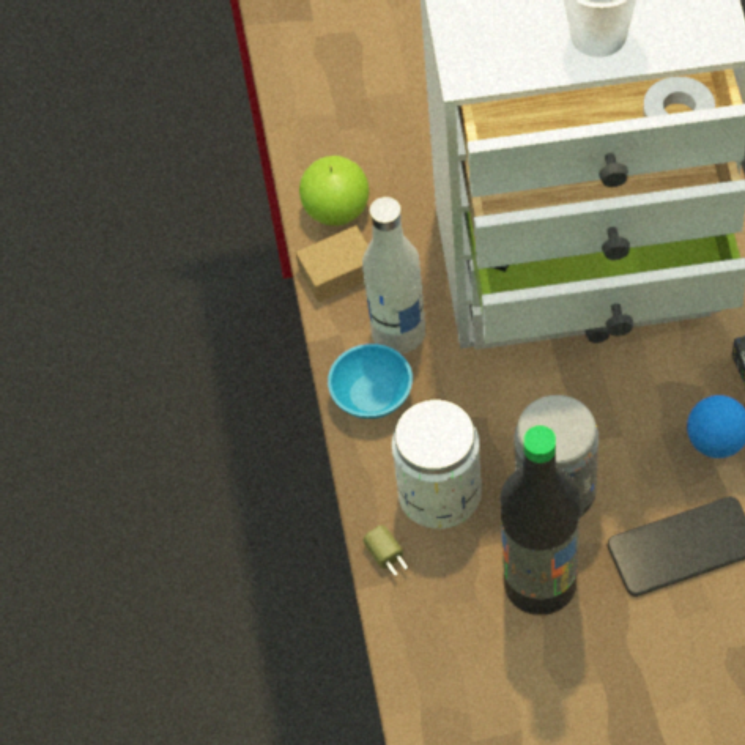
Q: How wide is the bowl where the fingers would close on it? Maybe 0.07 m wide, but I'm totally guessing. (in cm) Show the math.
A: Depth ≈ 227.7 cm
Edge pixels: (334, 399), (407, 363)
Size in the image = √((407 − 334)² + (399 − 363)²) = 81 px
Focal length ≈ 2110 px
Physical size = depth × size in the image ÷ focal length = 227.7 × 81 ÷ 2110 = 8.7 cm
